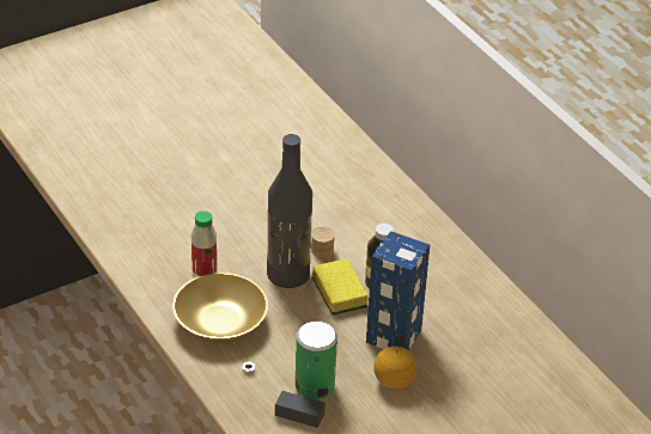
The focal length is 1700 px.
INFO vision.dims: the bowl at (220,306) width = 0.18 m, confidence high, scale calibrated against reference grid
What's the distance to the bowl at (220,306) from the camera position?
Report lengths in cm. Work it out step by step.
True size ≈ 18.0 cm (given)
Opposite edges: (174, 306), (267, 306)
Apparent size = 267 − 174 = 93 px
Depth = focal length × true size ÷ apparent size = 1700 × 18.0 ÷ 93 = 329.0 cm
